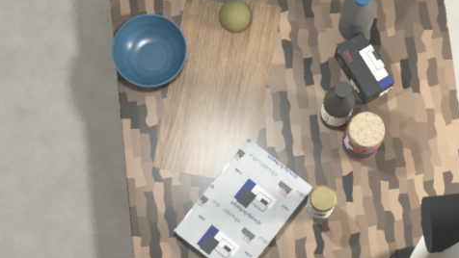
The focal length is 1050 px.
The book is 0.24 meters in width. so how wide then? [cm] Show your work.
Actual span: about 24.0 cm (from the question)
There's nothing to calculate: the width is 24.0 cm.
